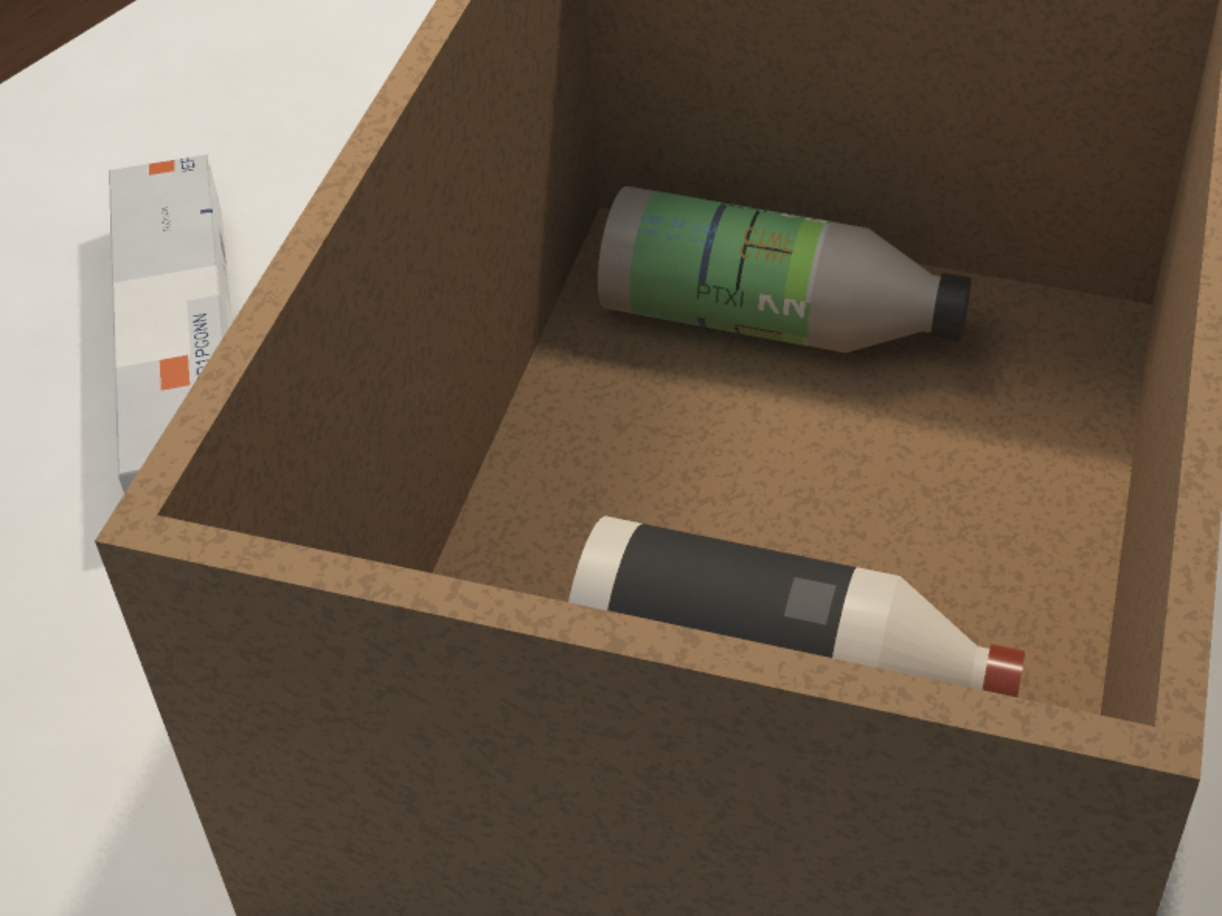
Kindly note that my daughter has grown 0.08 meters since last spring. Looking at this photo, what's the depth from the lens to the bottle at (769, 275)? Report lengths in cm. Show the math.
Actual size ~ 5.7 cm
Edges: (772, 339), (795, 215)
Size in pixels = sqrt((795 - 772)**2 + (339 - 215)**2) = 126 px
Focal length ~ 1860 px
Depth = focal length * actual size / size in pixels = 1860 * 5.7 / 126 = 84.1 cm
